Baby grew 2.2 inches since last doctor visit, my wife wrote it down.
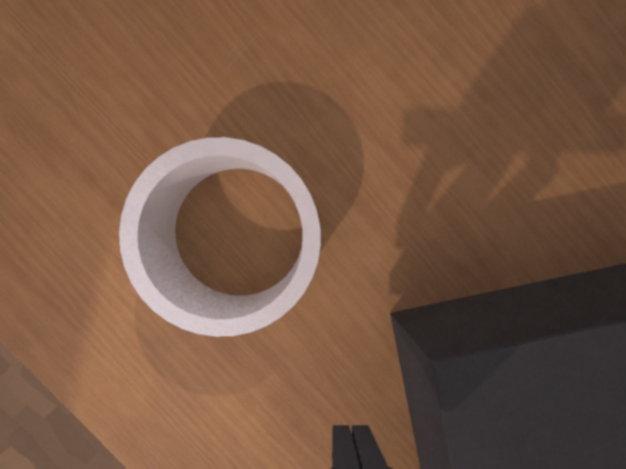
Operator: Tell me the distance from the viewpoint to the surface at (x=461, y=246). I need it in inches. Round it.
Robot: 8
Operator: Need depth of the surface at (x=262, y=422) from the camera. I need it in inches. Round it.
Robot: 9
